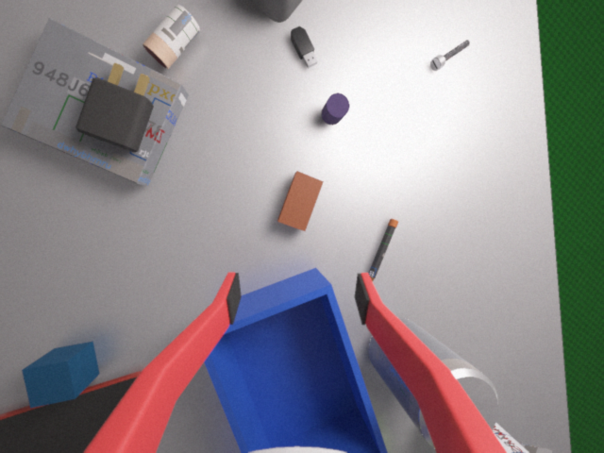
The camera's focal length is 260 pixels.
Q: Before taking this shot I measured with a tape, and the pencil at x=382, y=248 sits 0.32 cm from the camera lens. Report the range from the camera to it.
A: 0.32 cm can't be right. It looks like about 30 cm.
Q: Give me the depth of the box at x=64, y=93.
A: 22.8 cm
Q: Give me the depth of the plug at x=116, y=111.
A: 21.8 cm
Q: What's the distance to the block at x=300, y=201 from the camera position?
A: 27.2 cm
